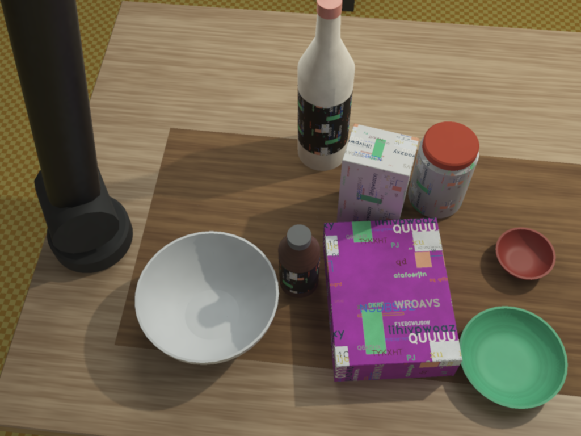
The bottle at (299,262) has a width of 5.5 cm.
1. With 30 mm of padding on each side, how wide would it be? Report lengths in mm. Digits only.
115
